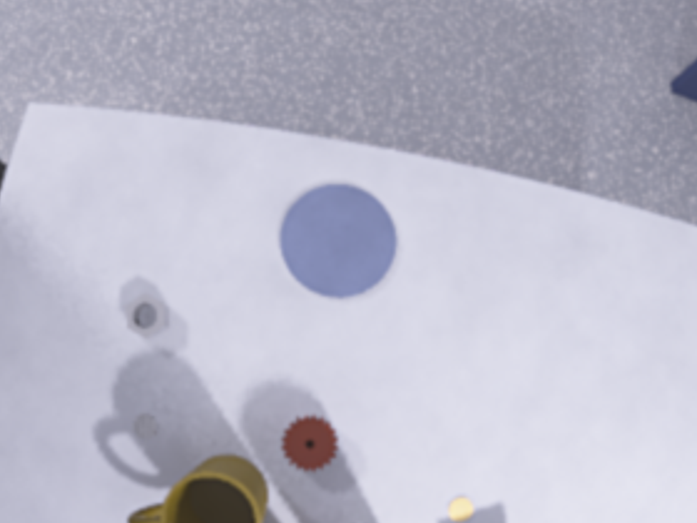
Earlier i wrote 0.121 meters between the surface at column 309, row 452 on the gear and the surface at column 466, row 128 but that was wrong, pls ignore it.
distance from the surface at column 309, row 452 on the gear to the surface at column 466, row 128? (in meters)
Roughly 0.973 meters.
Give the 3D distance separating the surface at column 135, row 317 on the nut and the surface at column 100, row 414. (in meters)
Straight line: 0.089 meters.
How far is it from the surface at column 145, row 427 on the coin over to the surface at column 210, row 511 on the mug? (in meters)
About 0.088 meters apart.
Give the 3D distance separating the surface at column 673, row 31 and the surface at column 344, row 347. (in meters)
~1.488 meters
